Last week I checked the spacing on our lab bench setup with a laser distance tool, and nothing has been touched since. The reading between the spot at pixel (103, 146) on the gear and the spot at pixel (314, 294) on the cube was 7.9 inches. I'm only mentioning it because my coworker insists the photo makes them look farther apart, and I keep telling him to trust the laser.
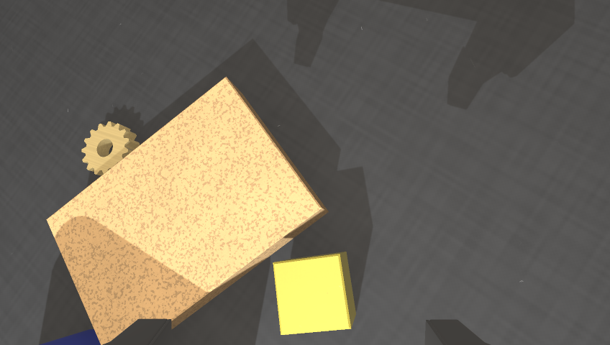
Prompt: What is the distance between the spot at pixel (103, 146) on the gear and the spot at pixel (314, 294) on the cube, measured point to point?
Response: 7.9 inches

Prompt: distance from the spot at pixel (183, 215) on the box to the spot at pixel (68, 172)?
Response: ~5.2 inches

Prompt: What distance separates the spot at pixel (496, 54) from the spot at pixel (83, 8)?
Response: ~13.4 inches

